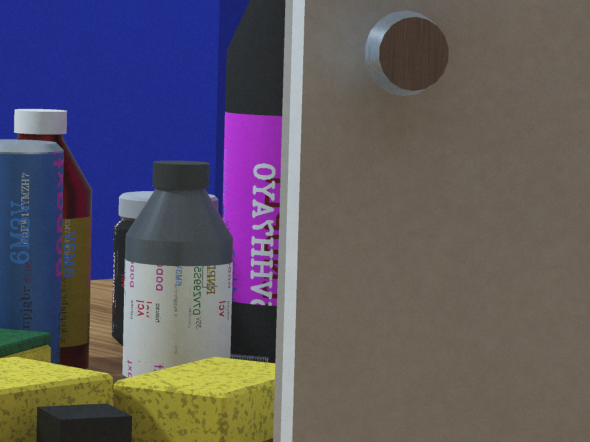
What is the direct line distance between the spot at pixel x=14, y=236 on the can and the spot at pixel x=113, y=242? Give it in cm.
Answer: approximately 253 cm
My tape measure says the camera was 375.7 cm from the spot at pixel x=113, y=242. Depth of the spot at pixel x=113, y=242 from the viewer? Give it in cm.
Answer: 375.7 cm
